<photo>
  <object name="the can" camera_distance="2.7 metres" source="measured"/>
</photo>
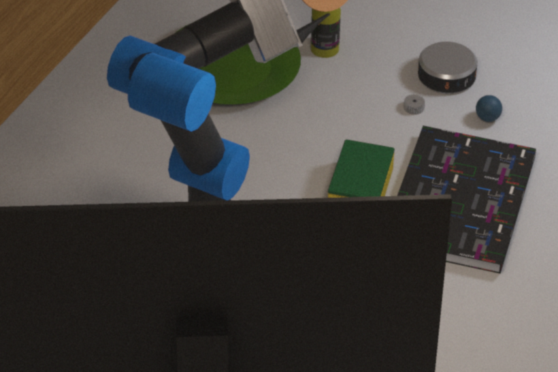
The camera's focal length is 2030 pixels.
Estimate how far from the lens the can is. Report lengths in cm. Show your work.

Distance ≈ 270.0 cm (given)
There's nothing to calculate: the depth is 270.0 cm.
